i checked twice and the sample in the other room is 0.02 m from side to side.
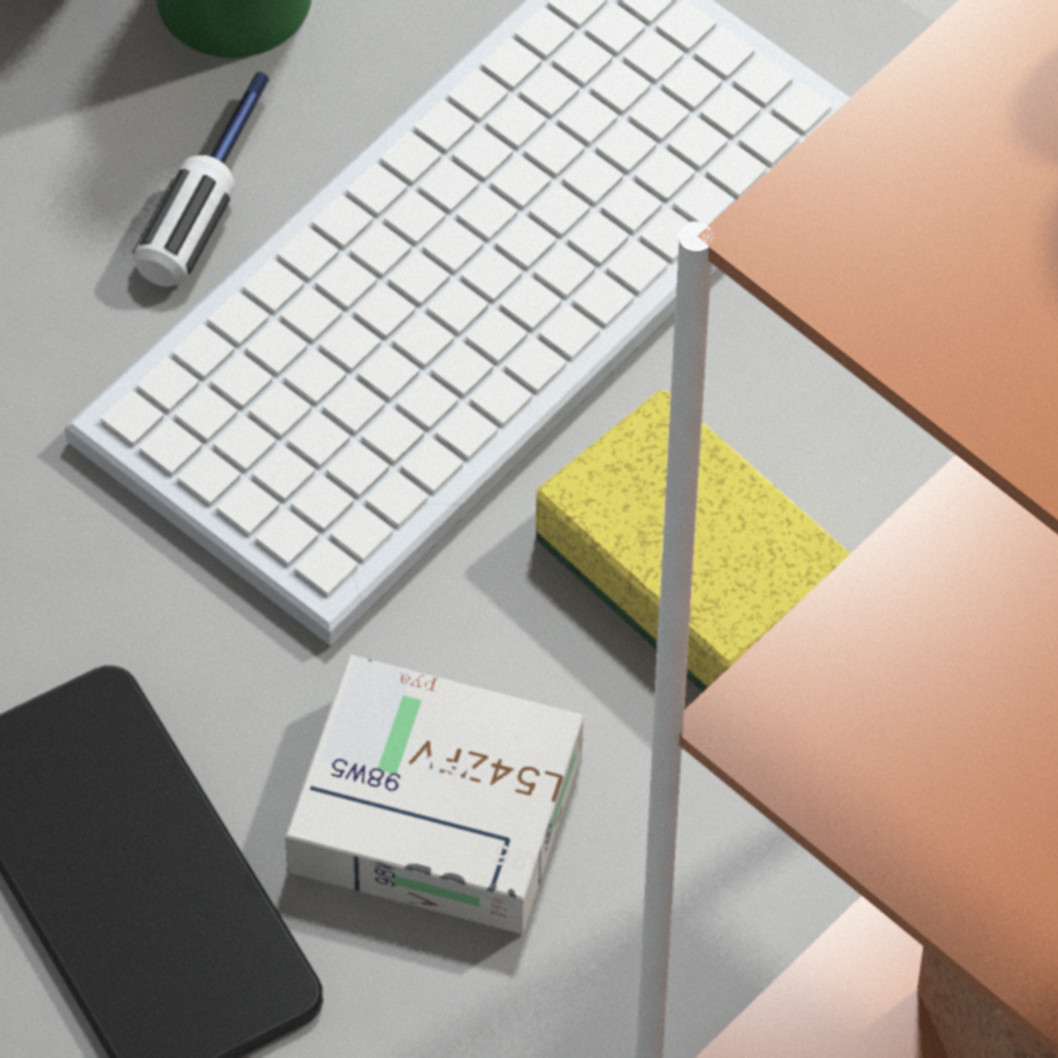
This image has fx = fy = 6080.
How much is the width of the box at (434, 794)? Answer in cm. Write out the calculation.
Distance ~ 211.9 cm
Opposite edges: (312, 761), (557, 826)
Span in pixels = sqrt((557 - 312)**2 + (826 - 761)**2) = 253 px
Actual span = distance * span in pixels / focal length = 211.9 * 253 / 6080 = 8.8 cm
